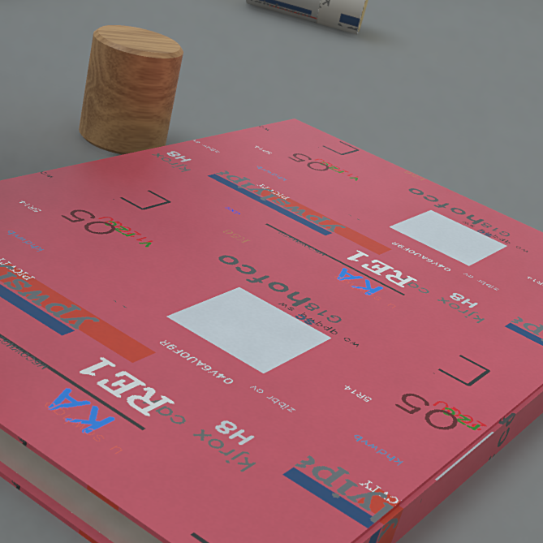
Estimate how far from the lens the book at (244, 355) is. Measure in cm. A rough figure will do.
23 centimeters
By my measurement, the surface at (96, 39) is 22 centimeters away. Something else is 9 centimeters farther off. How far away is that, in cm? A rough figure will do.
31 centimeters
